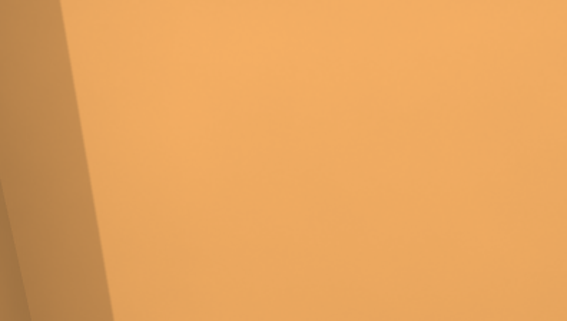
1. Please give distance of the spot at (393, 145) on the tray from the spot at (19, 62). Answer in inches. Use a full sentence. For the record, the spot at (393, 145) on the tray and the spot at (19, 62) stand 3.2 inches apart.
The 3D distance between the spot at (393, 145) on the tray and the spot at (19, 62) comes to 3.2 inches.
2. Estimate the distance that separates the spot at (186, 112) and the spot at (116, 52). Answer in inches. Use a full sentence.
The segment joining the spot at (186, 112) and the spot at (116, 52) has a length of 0.7 inches.
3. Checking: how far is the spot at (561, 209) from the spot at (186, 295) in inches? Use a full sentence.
A straight line from the spot at (561, 209) to the spot at (186, 295) would be 3.5 inches long.
